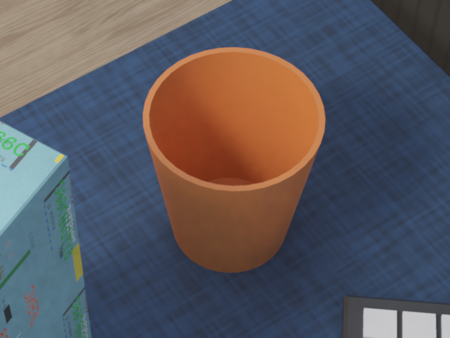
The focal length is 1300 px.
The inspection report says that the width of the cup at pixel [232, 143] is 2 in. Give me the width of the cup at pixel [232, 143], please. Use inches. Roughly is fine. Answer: Edge to edge, the cup at pixel [232, 143] spans 2 in.
